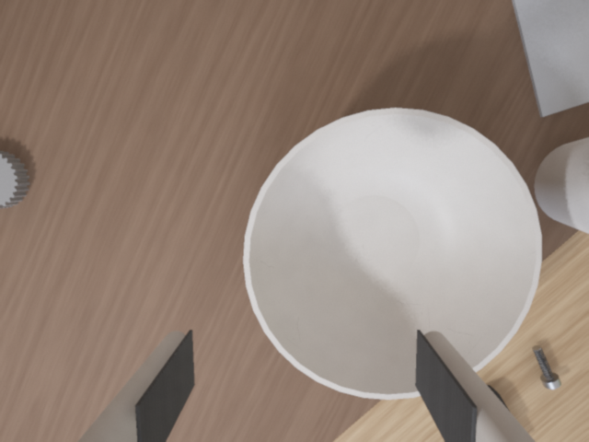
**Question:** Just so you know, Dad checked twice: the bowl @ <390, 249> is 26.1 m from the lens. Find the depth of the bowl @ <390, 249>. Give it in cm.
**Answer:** Roughly 26.1 centimetres. The 26.1 m figure must have the wrong number or unit.

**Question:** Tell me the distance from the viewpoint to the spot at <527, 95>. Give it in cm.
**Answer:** Around 25.1 centimetres

